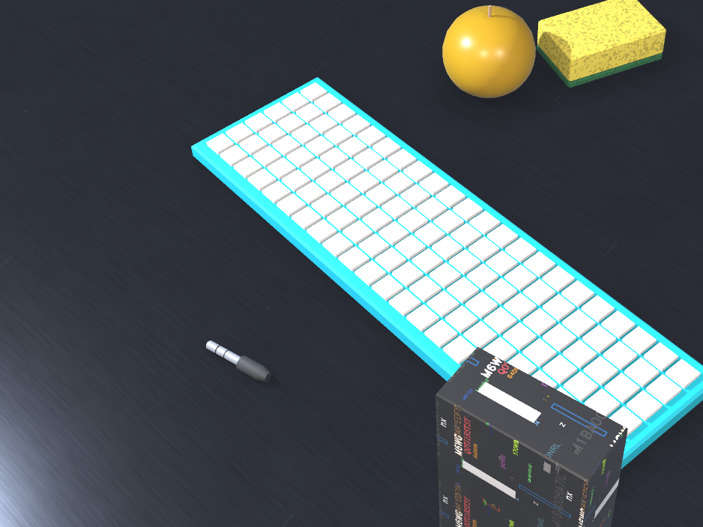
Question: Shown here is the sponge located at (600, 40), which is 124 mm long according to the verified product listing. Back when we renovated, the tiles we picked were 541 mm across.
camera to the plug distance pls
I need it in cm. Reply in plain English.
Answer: Depth: 97 centimeters.

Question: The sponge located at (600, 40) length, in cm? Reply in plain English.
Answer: Based on your figure, 12.4 centimeters.

